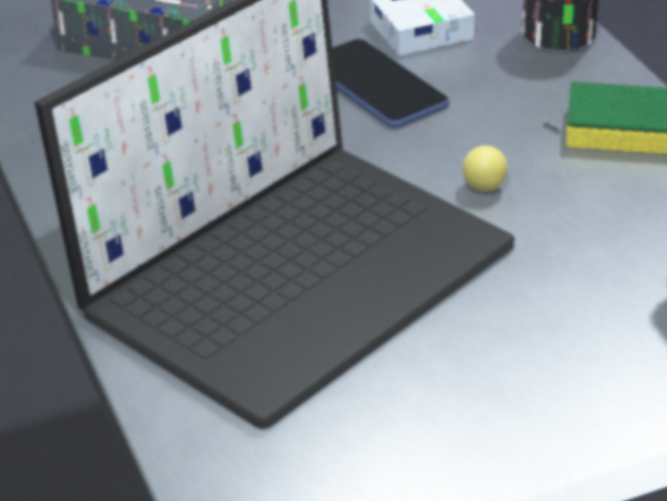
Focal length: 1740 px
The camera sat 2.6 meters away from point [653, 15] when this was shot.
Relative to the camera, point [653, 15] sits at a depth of 2.6 meters.
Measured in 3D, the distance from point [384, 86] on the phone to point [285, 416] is 0.4 meters.
